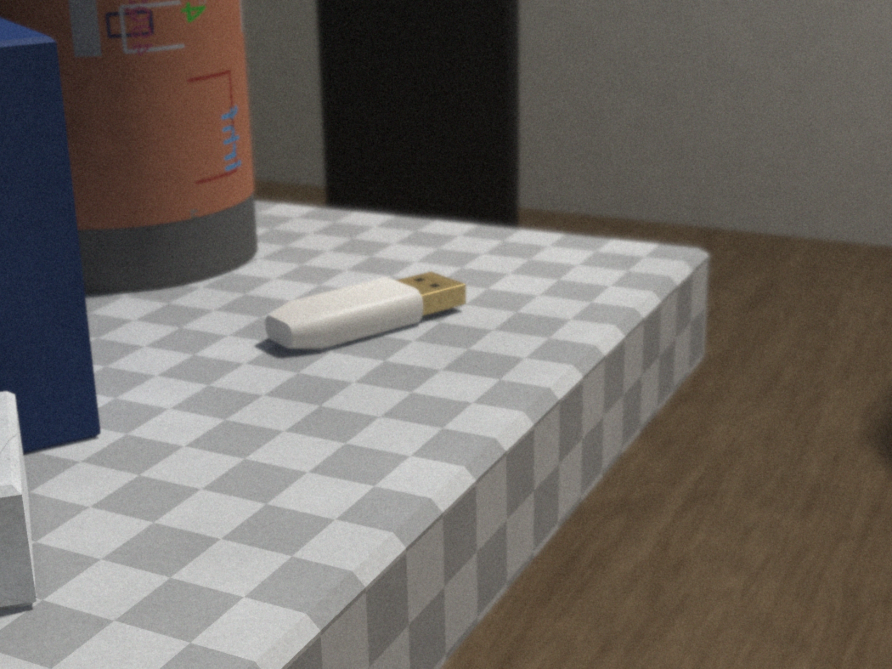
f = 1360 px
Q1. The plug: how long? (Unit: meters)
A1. 0.043

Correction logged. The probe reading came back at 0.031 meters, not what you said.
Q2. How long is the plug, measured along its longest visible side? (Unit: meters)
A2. 0.031

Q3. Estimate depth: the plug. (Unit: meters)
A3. 0.191

